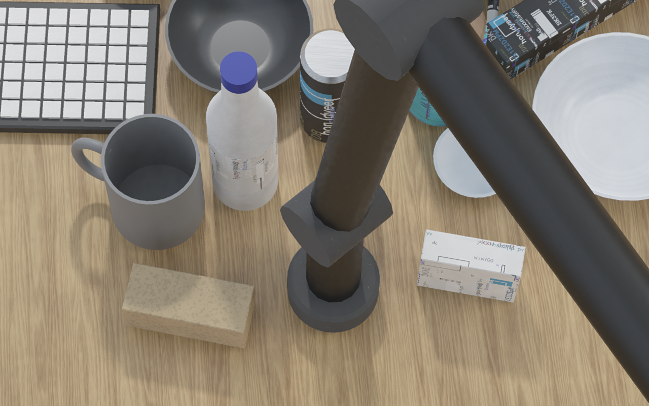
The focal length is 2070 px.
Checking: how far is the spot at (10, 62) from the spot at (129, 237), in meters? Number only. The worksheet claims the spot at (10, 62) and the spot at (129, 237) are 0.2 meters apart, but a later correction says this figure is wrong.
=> 0.21
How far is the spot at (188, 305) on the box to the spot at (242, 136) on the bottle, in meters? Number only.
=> 0.16
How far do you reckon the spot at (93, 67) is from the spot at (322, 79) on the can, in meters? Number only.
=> 0.25
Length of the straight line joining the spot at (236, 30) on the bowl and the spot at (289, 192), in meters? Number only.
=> 0.17
